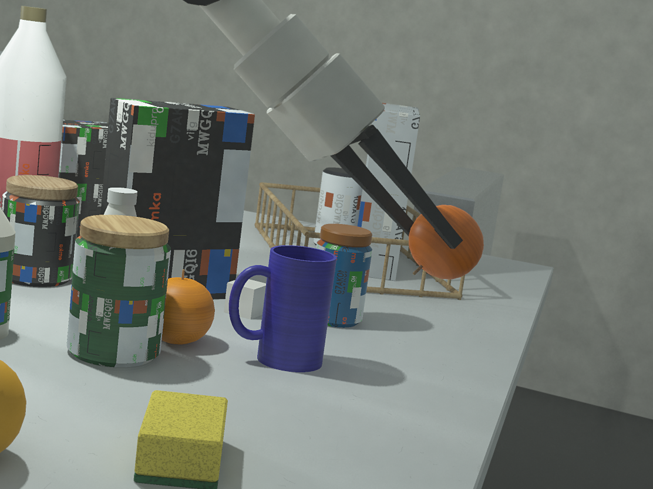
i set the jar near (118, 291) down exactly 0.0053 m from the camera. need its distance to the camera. I think there's been a mix-up: it looks like 0.94 m, not 0.0053 m.
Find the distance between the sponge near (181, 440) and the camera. It's roughly 0.73 m from the lens.
